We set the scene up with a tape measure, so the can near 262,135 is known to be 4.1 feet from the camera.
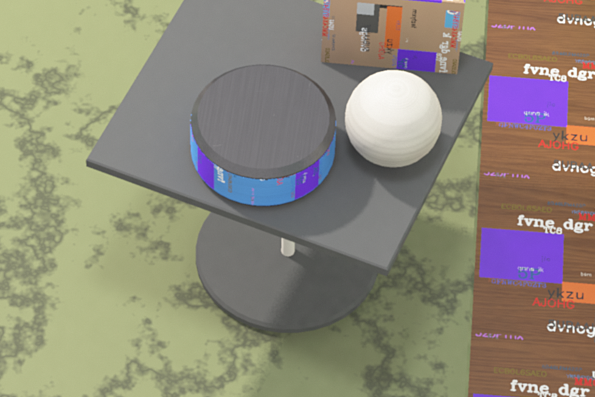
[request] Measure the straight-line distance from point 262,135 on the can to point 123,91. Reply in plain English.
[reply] 0.7 feet
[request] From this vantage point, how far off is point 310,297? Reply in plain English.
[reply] That's 4.5 feet.
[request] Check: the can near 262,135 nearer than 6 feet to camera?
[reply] Yes
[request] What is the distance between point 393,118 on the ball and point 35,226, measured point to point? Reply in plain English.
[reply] Straight line: 0.8 feet.
